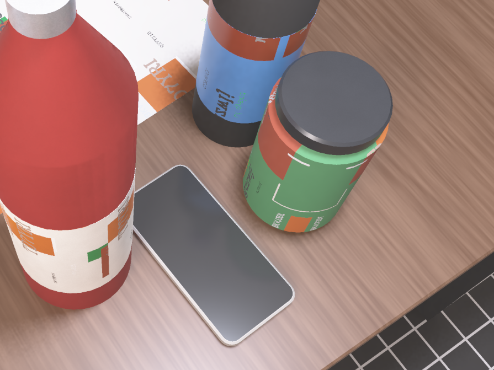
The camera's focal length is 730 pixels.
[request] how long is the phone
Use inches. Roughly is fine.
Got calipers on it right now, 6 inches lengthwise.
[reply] 6
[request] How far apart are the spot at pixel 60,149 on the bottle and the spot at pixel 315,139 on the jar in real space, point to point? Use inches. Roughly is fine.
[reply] 8
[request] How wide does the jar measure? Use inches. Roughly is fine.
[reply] 3
